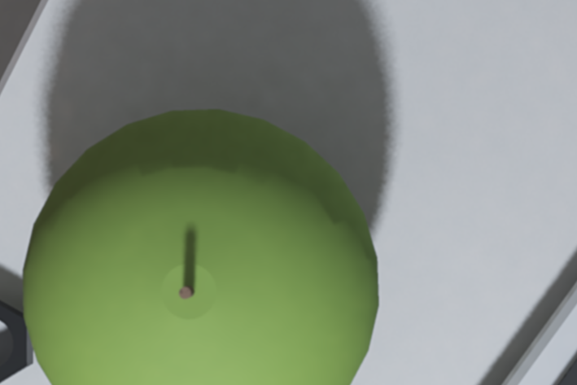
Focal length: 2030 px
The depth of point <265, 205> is 44 centimetres.
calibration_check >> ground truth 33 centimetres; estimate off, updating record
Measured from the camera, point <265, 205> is 33 centimetres away.
